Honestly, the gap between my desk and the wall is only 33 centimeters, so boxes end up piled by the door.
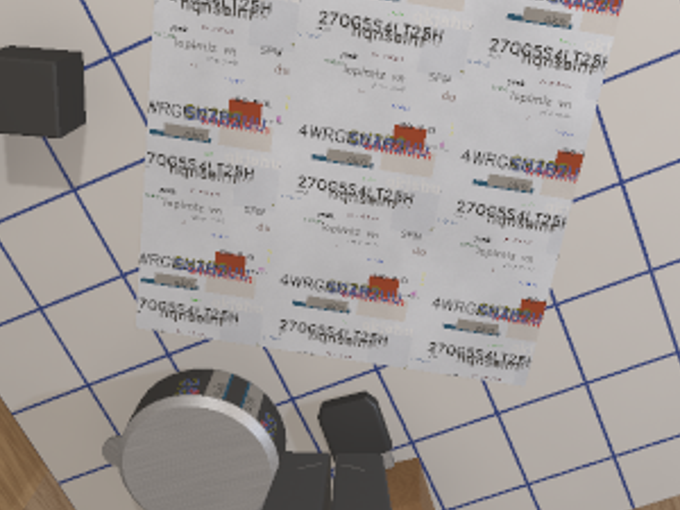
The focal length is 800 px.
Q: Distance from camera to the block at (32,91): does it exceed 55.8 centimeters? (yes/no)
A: No.
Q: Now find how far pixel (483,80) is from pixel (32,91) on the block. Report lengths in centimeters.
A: 20.2 centimeters.
